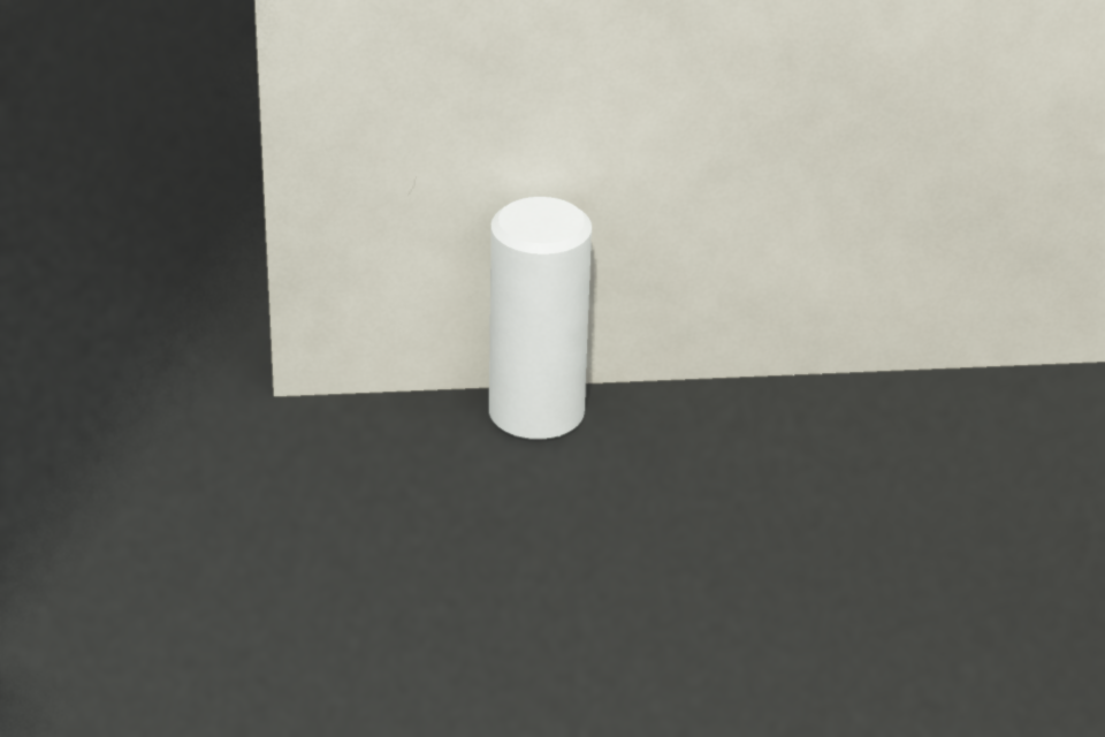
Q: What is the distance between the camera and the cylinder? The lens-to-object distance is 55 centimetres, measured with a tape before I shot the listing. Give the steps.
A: Depth = 55.0 cm (from the question)
Answer: 55.0 cm
